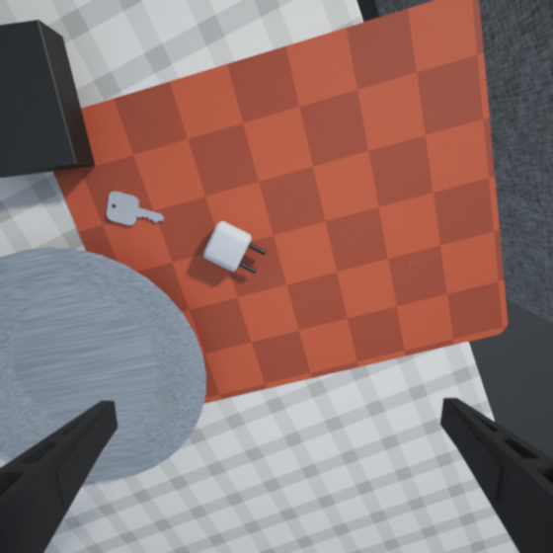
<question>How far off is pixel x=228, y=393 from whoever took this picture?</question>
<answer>That's 34.4 centimetres.</answer>
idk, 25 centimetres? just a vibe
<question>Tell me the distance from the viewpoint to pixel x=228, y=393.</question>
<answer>Somewhere near 34.4 centimetres.</answer>
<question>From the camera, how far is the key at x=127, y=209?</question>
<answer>About 29.1 centimetres from the camera.</answer>
